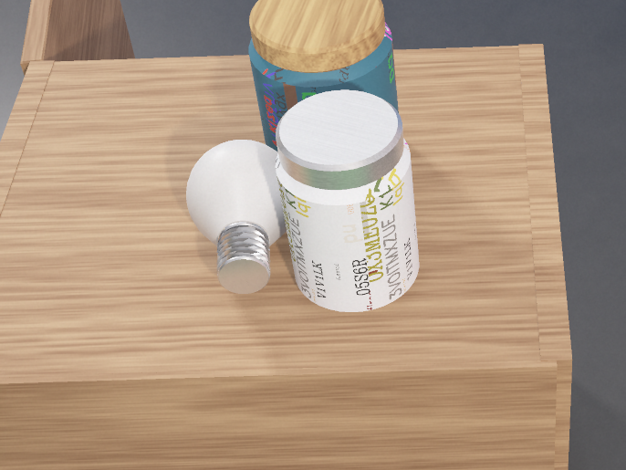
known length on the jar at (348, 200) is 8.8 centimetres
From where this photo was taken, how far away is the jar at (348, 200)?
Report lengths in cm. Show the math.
Physical size ≈ 8.8 cm (given)
Opposite edges: (337, 90), (355, 311)
Size in pixels = √((355 − 337)² + (311 − 90)²) = 222 px
Focal length ≈ 1300 px
Depth = focal length × physical size / size in pixels = 1300 × 8.8 / 222 = 51.5 cm
